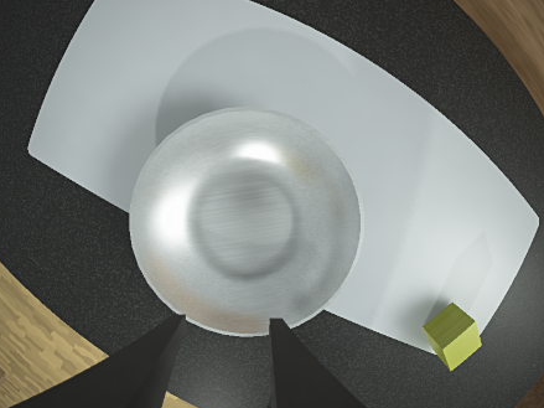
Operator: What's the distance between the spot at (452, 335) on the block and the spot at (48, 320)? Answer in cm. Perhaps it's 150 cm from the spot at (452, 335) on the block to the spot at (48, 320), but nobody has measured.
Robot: 146 cm.
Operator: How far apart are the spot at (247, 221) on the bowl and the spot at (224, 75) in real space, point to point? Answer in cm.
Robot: 12.3 cm.
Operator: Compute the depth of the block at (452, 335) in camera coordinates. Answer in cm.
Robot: 22.2 cm.
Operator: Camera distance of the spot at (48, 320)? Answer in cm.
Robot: 92.6 cm.
